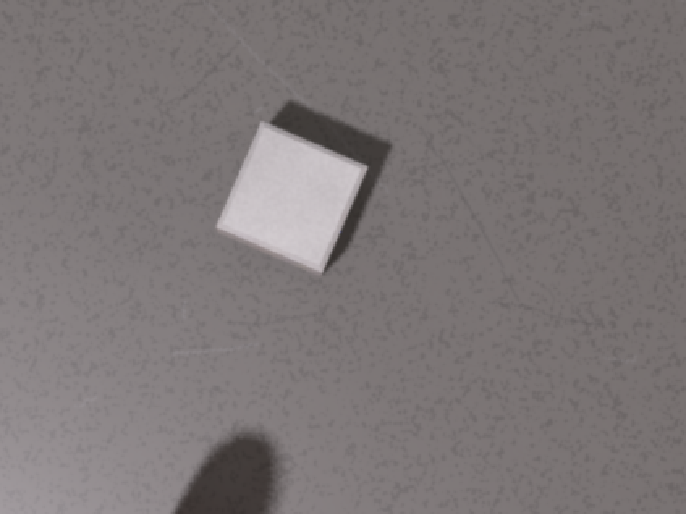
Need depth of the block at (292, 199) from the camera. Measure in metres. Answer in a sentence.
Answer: Relative to the camera, the block at (292, 199) sits at a depth of 0.573 m.
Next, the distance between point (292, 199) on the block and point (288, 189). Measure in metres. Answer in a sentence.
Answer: The segment joining point (292, 199) on the block and point (288, 189) has a length of 0.002 m.
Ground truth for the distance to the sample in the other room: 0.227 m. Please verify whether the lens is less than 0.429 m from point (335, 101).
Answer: nope
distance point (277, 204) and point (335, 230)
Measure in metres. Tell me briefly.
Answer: Point (277, 204) and point (335, 230) are 0.013 m apart.
